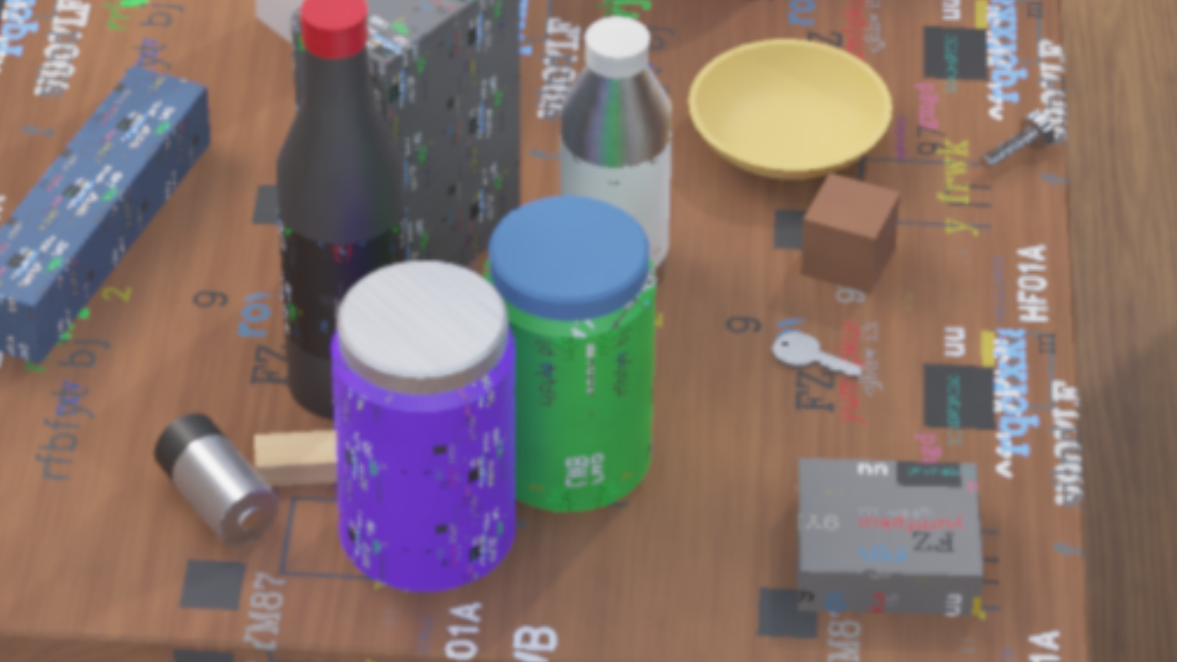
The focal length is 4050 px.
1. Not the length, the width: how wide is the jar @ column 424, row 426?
Around 0.08 m
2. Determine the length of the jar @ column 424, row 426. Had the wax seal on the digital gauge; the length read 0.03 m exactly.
Around 0.15 m
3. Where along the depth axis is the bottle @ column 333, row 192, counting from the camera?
Around 1.86 m
